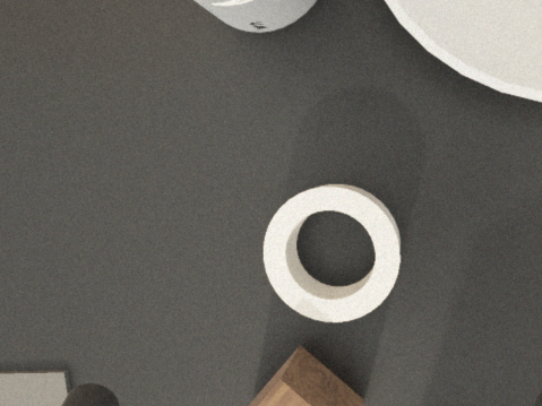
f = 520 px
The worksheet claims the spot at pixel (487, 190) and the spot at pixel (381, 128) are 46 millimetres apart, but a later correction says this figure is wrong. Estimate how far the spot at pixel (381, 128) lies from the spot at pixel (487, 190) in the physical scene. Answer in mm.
Approx. 44 millimetres
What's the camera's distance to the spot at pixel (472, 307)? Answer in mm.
Approx. 189 millimetres
